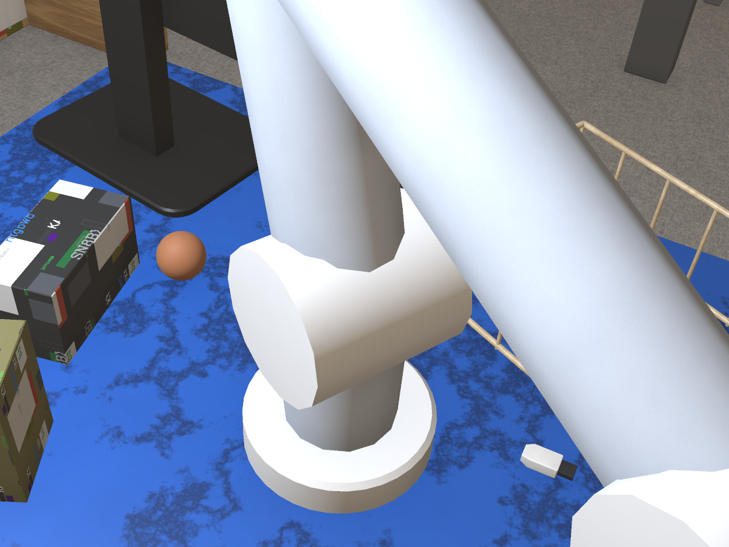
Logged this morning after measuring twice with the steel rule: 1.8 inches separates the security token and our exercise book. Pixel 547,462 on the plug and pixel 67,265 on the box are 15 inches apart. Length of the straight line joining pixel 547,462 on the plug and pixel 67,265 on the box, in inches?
That's given as 15 inches.

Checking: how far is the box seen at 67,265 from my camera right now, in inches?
That's 26.7 inches.

